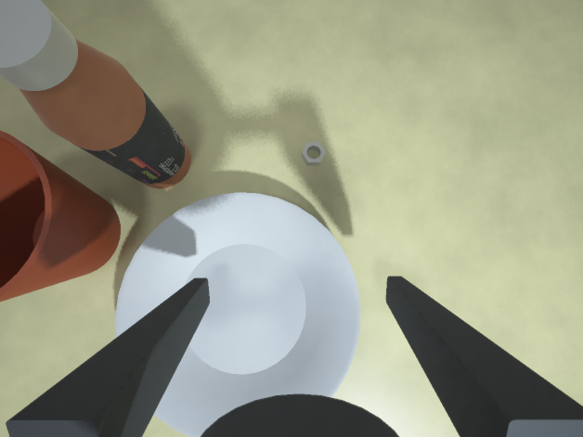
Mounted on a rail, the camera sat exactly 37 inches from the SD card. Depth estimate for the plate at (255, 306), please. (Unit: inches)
8.1 inches
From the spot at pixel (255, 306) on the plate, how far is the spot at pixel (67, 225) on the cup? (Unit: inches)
4.9 inches
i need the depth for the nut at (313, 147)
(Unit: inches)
8.9 inches
